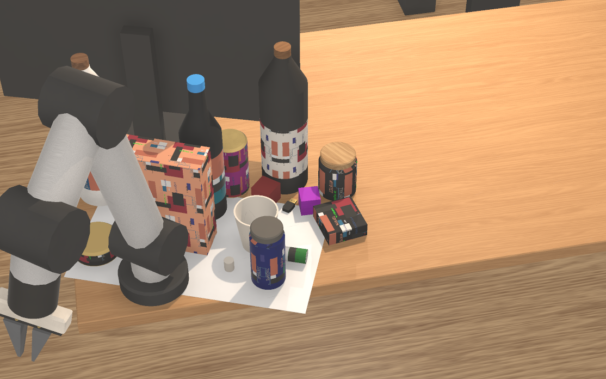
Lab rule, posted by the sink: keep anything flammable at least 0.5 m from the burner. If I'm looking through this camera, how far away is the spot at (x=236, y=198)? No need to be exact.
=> Roughly 2.1 m.
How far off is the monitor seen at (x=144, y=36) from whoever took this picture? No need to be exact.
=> Around 2 m.
